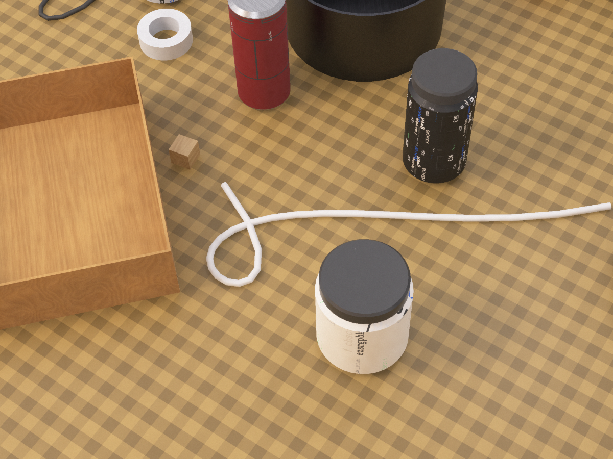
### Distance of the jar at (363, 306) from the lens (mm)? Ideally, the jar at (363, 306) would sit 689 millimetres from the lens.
863 millimetres.

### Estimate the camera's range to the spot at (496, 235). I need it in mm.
1015 millimetres.

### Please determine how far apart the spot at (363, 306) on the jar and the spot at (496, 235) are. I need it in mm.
207 millimetres.

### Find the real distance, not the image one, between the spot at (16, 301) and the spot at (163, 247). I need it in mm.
142 millimetres.

